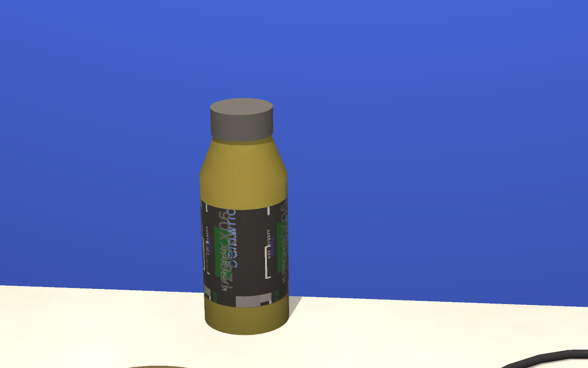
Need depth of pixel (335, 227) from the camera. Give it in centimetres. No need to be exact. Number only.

90

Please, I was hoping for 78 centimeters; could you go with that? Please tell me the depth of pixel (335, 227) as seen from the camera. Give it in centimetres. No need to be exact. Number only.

90

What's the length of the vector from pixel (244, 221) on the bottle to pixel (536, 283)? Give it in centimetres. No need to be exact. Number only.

39

